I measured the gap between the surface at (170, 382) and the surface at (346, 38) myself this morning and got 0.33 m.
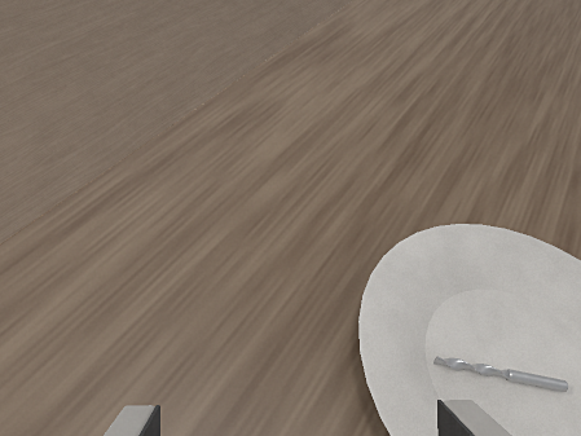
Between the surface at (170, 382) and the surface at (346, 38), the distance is 0.33 m.
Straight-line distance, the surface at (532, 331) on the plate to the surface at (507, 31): 0.353 m.
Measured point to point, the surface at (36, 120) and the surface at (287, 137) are 1.581 m apart.
